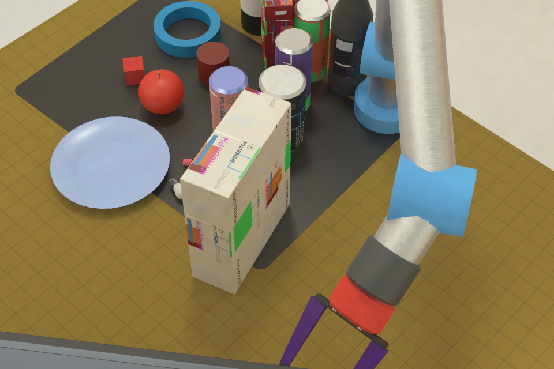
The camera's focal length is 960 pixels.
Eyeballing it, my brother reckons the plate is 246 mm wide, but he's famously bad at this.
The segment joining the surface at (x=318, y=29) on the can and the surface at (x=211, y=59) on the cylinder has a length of 172 mm.
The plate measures 168 mm across.
